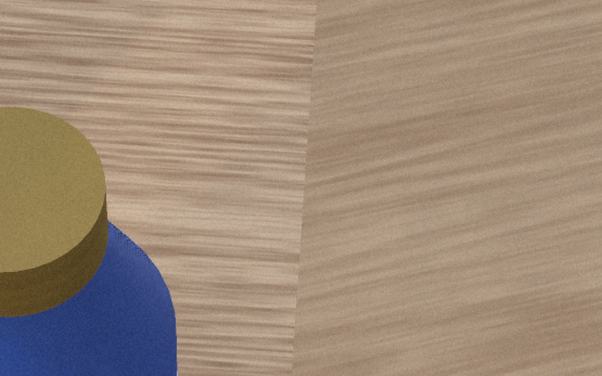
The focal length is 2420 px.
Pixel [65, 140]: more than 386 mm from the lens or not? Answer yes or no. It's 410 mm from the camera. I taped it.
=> Yes.
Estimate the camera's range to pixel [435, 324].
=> 1527 mm.
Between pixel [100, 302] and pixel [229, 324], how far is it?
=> 155 mm.
